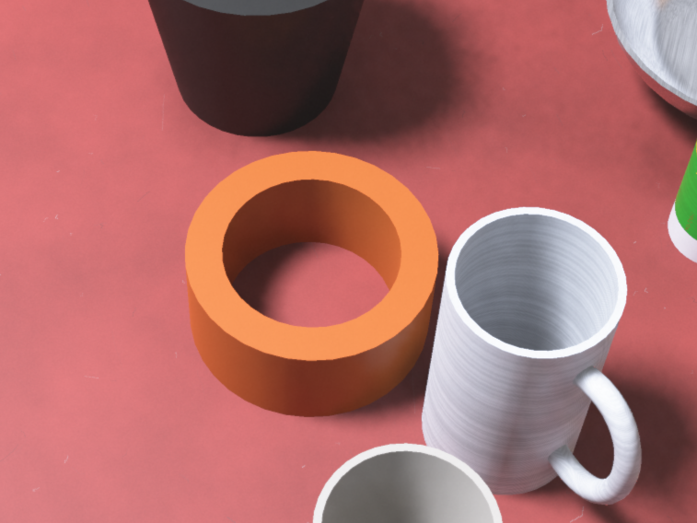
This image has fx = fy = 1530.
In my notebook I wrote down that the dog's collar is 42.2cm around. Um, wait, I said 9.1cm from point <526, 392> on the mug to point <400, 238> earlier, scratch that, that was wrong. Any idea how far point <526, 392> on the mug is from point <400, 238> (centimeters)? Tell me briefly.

The Euclidean distance from point <526, 392> on the mug to point <400, 238> measures 11.2 cm.

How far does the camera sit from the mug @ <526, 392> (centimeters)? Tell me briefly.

The distance between the lens and the mug @ <526, 392> is 57 cm.

